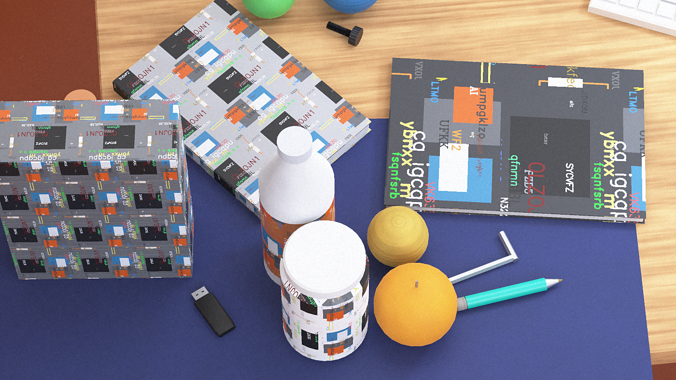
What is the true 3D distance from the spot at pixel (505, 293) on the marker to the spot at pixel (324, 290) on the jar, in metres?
About 0.21 m.
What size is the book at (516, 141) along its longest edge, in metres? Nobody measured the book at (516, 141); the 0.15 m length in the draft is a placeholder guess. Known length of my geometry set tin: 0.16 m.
Approximately 0.24 m.
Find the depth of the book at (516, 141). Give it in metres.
About 1.94 m.
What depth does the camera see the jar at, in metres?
I'd say 1.72 m.
